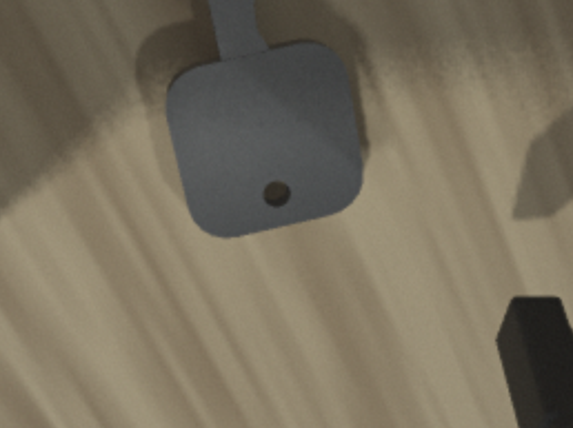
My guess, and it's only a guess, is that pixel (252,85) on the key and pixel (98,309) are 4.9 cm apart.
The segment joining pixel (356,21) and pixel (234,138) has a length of 2.3 cm.
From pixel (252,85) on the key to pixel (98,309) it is 4.2 cm.
